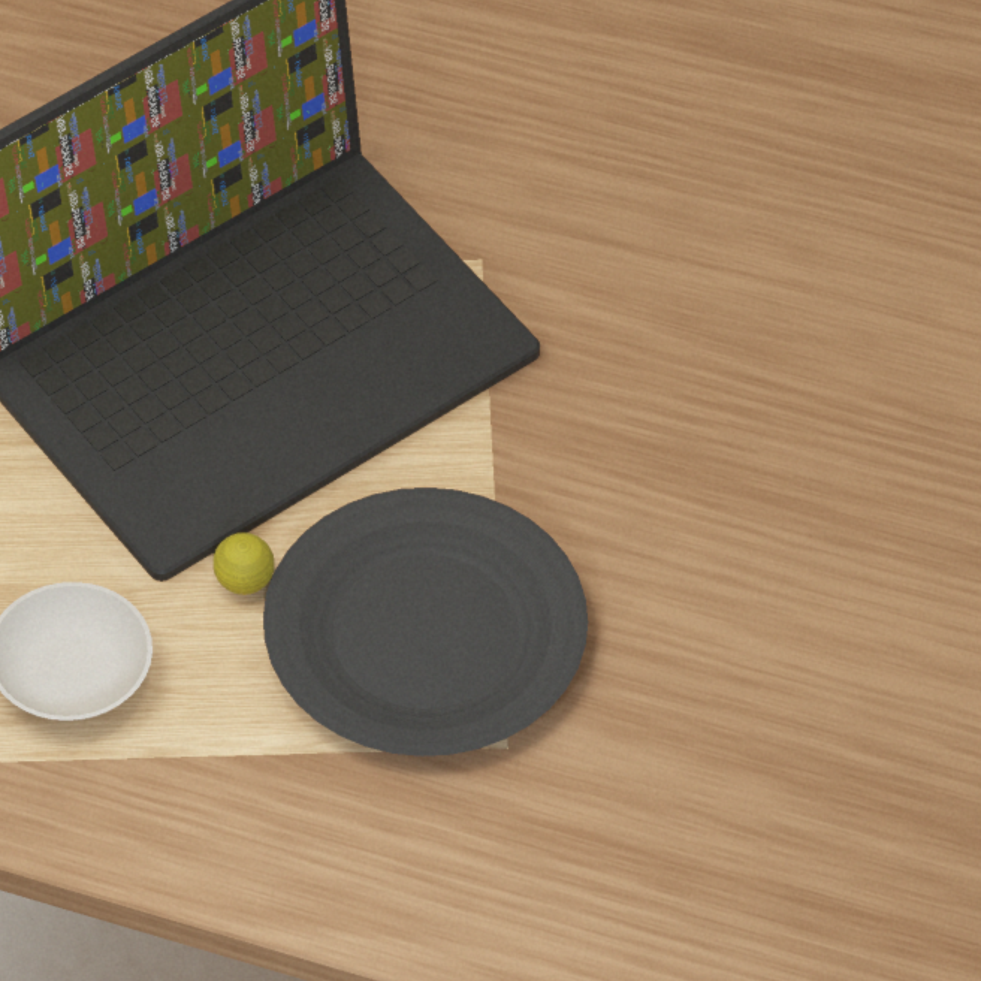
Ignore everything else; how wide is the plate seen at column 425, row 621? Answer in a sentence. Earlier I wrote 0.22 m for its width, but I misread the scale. In reality, the plate seen at column 425, row 621 is 0.21 m wide.
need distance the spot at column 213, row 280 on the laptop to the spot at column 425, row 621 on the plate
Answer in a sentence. The Euclidean distance from the spot at column 213, row 280 on the laptop to the spot at column 425, row 621 on the plate measures 0.3 m.
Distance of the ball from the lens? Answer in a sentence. The depth of the ball is 3.33 m.
